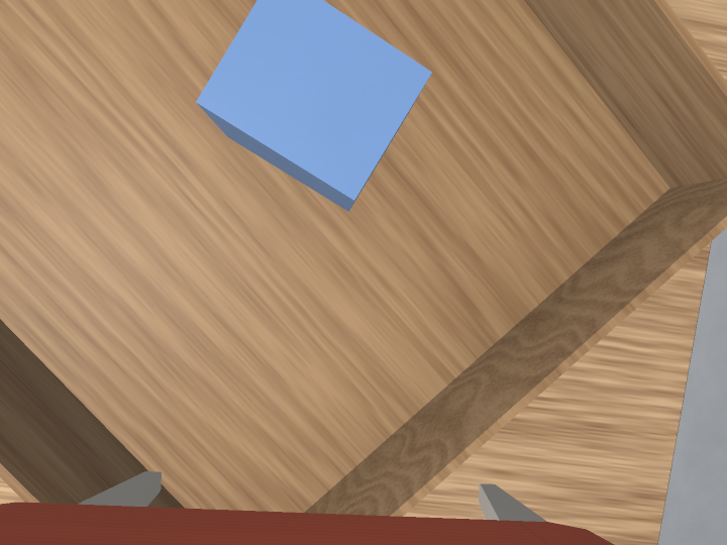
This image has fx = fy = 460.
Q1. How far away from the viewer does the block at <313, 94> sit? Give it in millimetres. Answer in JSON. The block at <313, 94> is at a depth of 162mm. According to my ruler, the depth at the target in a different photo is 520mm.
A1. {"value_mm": 162}

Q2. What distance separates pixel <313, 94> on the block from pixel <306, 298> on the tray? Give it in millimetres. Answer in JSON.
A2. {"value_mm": 93}

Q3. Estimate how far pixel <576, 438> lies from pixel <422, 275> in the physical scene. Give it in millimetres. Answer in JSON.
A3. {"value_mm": 116}

